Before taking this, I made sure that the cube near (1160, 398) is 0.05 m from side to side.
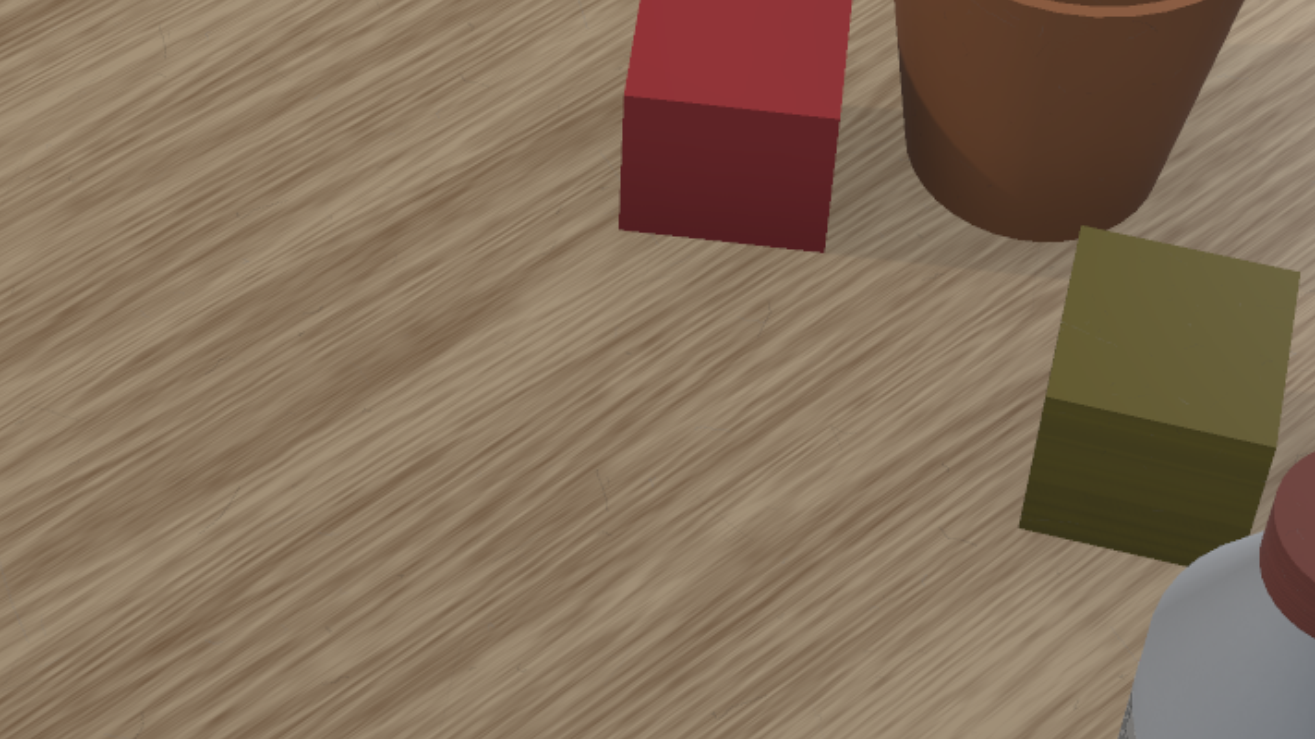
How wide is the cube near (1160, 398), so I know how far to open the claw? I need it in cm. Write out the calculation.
True span ≈ 5.0 cm (given)
There's nothing to calculate: the width is 5.0 cm.
